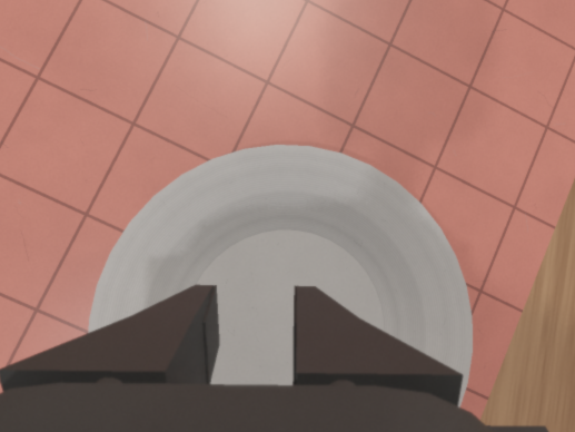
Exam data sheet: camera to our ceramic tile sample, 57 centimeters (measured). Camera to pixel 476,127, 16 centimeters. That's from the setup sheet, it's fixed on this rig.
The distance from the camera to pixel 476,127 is 16 centimeters.
